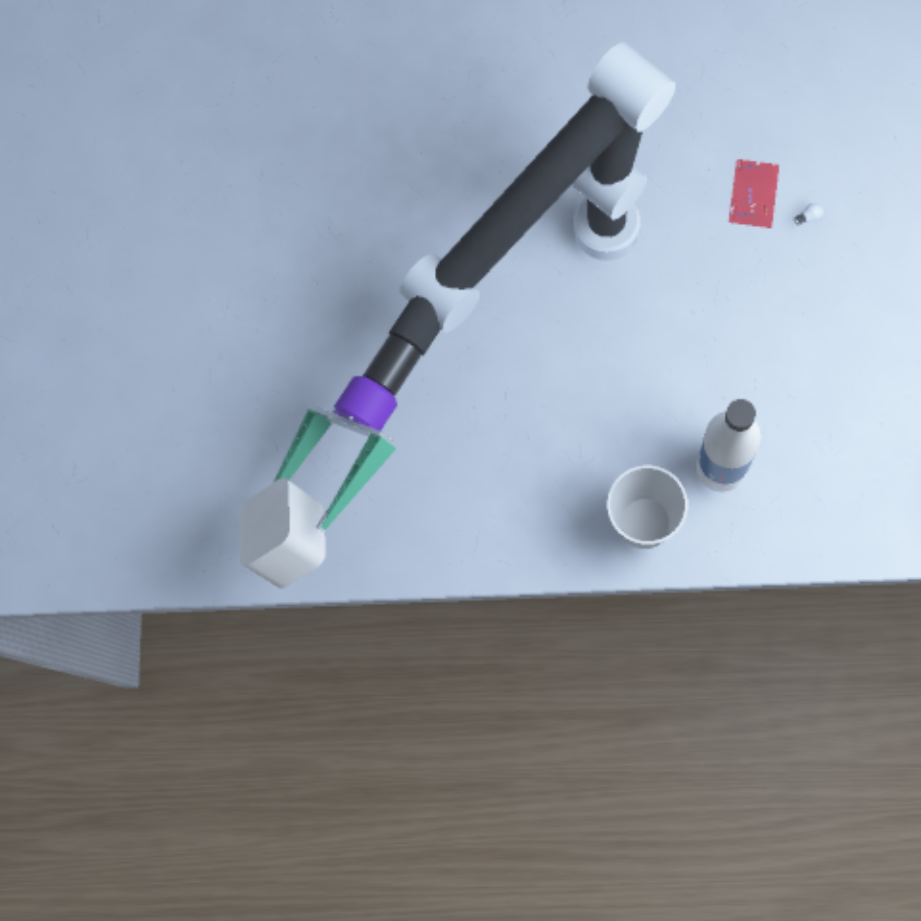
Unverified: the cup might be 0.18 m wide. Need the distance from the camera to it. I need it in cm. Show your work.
Actual size: about 8.7 cm
Endpoints: (609, 507), (685, 507)
Size in pixels = 685 - 609 = 76 px
Focal length: about 1400 px
Depth = focal length * actual size / size in pixels = 1400 * 8.7 / 76 = 160.3 cm
